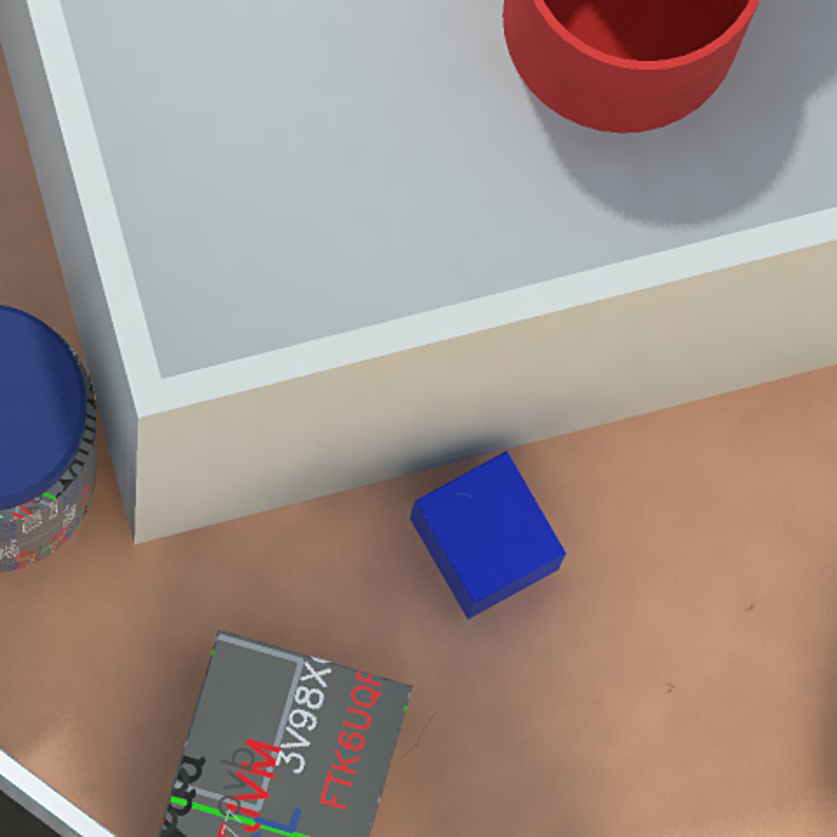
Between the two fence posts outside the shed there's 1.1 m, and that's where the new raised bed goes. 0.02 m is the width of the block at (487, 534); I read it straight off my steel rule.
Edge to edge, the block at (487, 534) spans 0.02 m.
